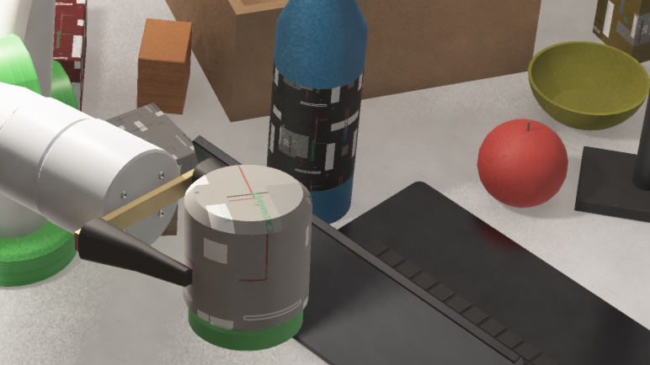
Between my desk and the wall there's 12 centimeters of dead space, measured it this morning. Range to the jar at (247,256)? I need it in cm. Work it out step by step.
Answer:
Actual size ~ 7.7 cm
Opposite edges: (183, 258), (309, 258)
Size in pixels = 309 - 183 = 126 px
Focal length ~ 2400 px
Distance from the camera = focal length * actual size / size in pixels = 2400 * 7.7 / 126 = 146.7 cm
